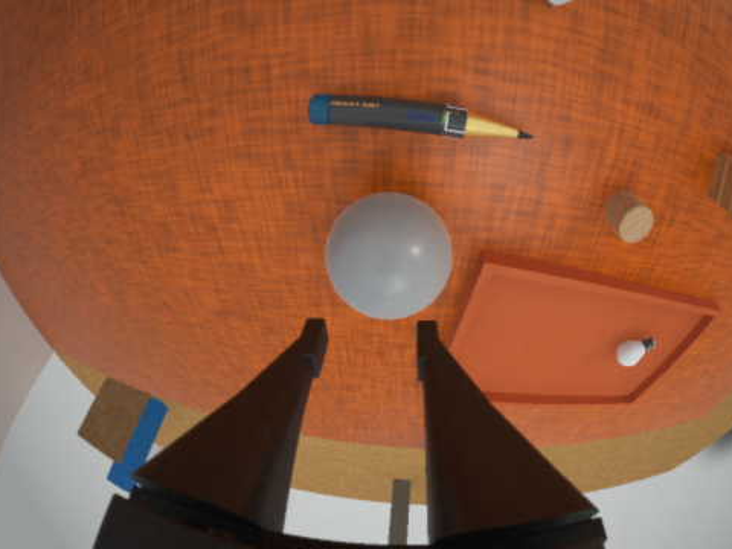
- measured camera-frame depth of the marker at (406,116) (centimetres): 13.7
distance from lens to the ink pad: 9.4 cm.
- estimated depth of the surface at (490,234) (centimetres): 18.6
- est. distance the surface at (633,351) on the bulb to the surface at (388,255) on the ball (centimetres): 24.4
